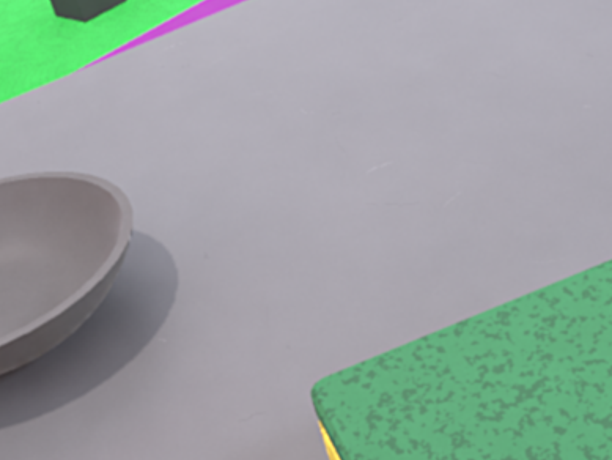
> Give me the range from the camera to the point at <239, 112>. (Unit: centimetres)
35.9
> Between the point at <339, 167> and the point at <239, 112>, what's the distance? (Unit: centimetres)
6.2
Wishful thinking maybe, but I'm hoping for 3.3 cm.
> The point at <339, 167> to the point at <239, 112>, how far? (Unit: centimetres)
6.2
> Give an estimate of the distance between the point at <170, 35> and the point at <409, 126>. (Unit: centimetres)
15.3
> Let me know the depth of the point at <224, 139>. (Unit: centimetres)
34.5
